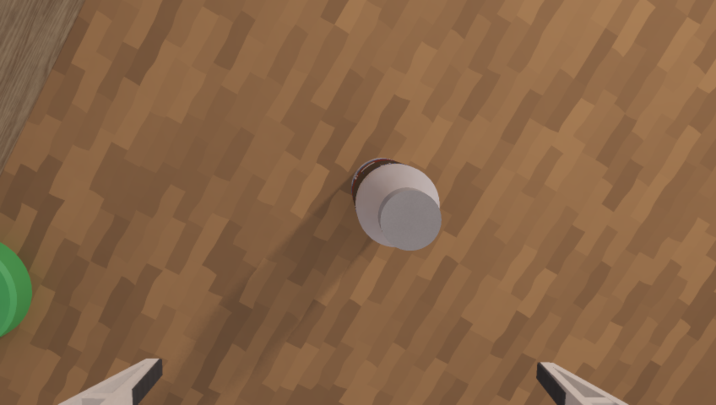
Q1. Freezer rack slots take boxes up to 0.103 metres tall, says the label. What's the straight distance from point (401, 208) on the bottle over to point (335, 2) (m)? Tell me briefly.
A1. About 0.206 metres.

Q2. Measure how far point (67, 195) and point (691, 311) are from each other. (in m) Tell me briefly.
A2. Straight line: 0.541 metres.

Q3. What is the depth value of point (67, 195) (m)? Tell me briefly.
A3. Maybe 0.348 metres.

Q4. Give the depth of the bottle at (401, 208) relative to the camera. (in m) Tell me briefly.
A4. Roughly 0.211 metres.

